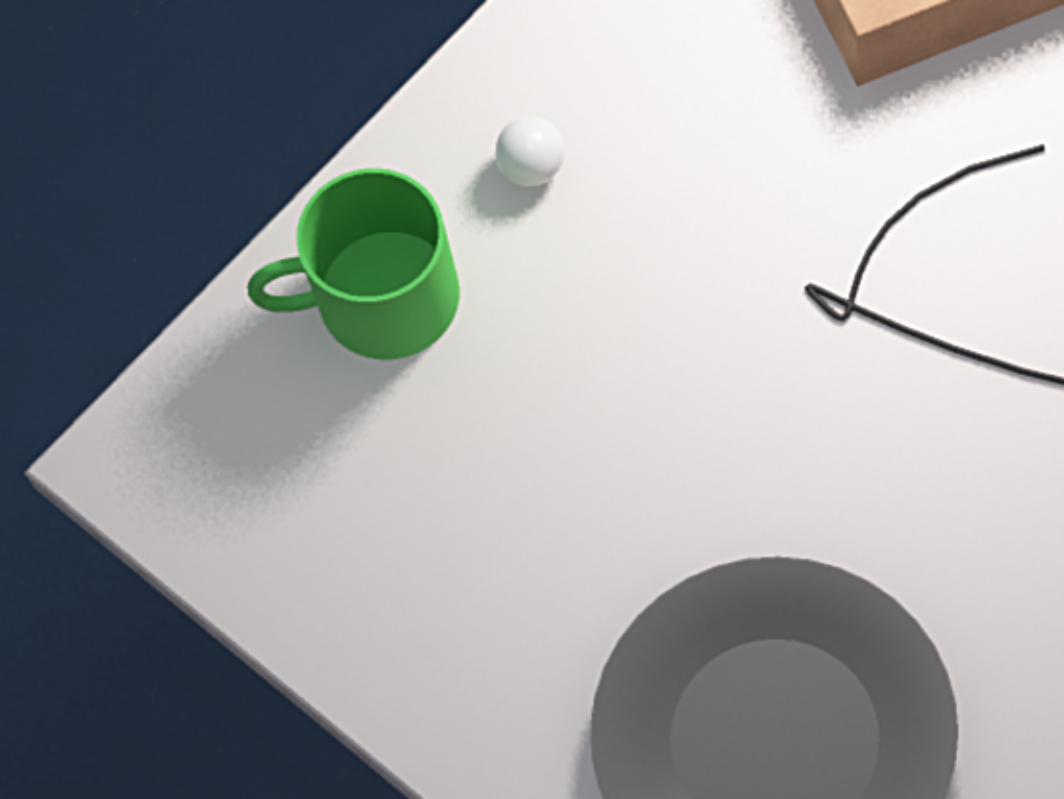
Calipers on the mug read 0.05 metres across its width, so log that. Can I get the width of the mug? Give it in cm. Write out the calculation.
True span = 5.0 cm (given)
Answer: 5.0 cm
